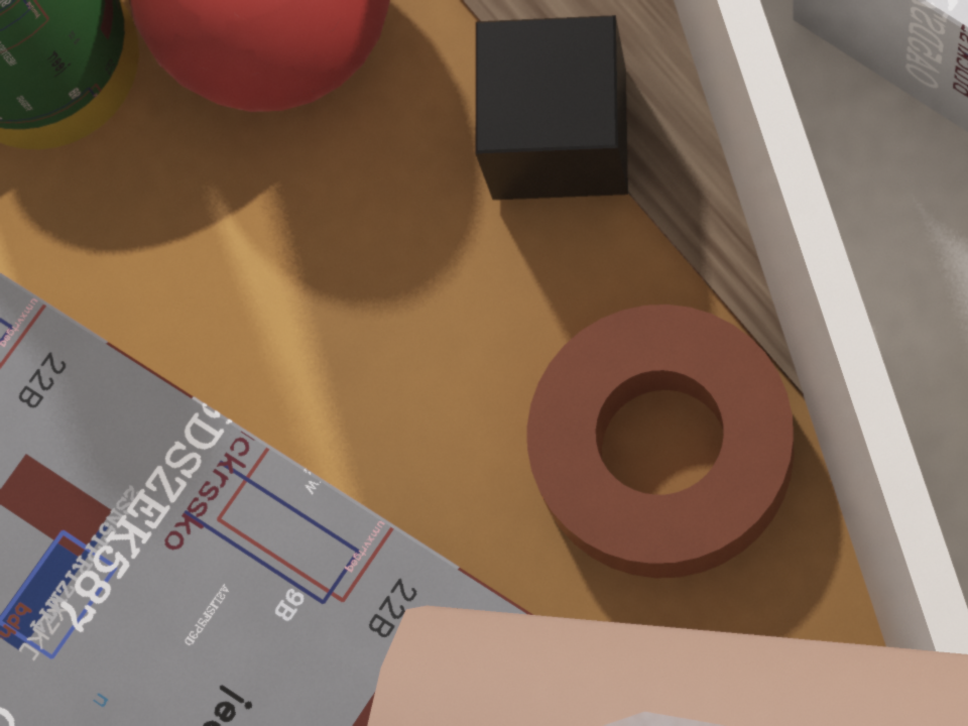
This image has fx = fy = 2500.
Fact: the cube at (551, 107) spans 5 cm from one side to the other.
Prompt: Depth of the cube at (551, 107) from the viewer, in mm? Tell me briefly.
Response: Seen from the camera, the cube at (551, 107) lies at a depth of 830mm.

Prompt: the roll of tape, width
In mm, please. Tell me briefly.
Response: The roll of tape measures 87mm across.

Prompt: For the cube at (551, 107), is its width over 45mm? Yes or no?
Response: Yes

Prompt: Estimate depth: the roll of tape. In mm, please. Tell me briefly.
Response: The distance from the camera to the roll of tape is 830mm.

